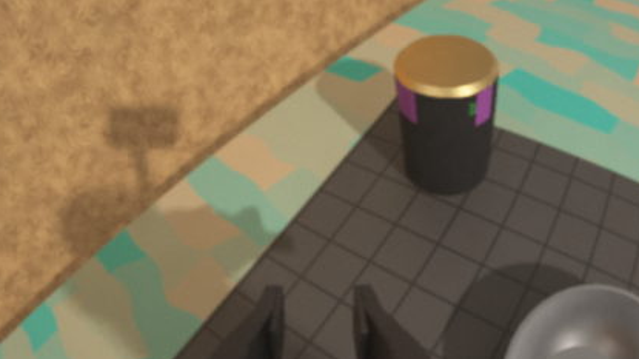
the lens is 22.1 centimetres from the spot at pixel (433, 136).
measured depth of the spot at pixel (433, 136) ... 22.1 centimetres
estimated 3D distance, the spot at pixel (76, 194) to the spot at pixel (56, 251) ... 7.1 centimetres
